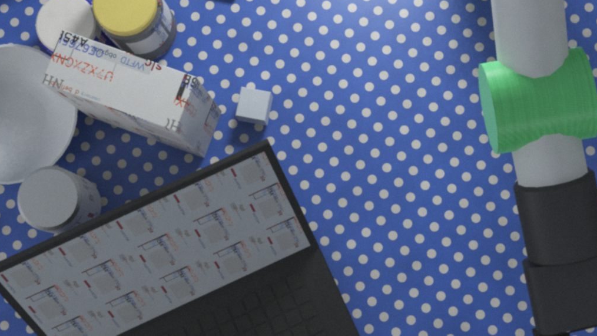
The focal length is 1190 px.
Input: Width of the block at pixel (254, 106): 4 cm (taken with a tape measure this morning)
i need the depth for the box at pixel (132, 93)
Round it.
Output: 128 cm.
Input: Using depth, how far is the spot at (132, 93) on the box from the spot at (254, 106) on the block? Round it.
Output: 22 cm.
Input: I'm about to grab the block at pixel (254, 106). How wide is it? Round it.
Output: 4 cm.
